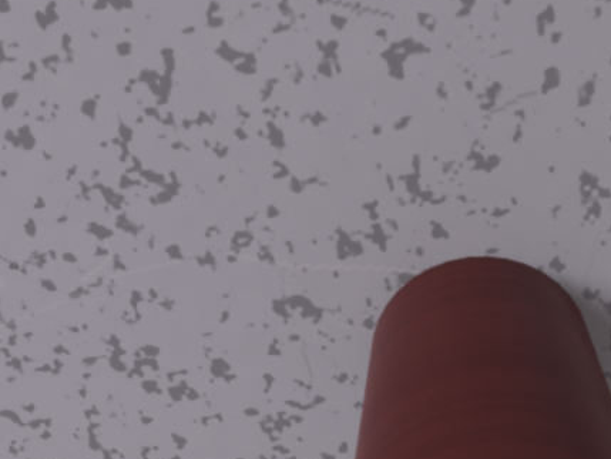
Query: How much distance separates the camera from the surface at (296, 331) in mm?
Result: 170
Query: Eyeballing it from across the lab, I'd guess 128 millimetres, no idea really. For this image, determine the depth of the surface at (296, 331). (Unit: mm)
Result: 170
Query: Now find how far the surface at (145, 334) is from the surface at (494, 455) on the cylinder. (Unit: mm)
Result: 96
